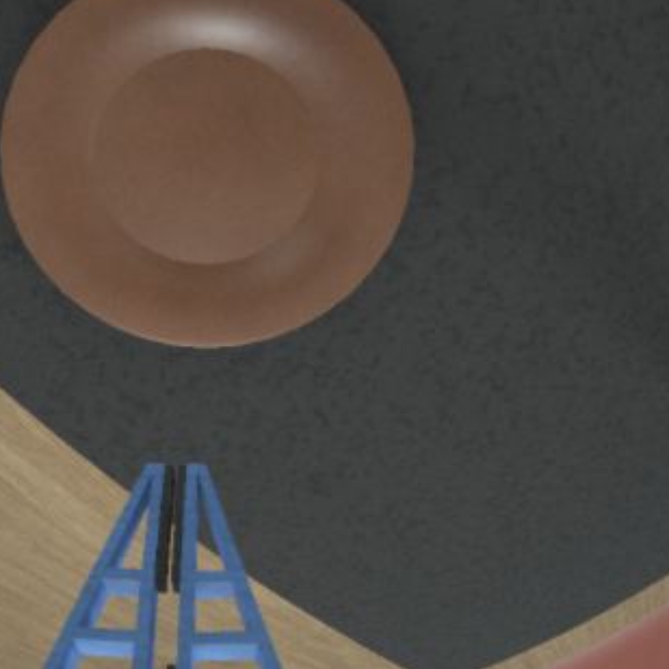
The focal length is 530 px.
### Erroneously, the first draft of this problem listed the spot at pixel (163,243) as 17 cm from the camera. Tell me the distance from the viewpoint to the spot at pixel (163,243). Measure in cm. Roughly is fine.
I'd say 19 cm.

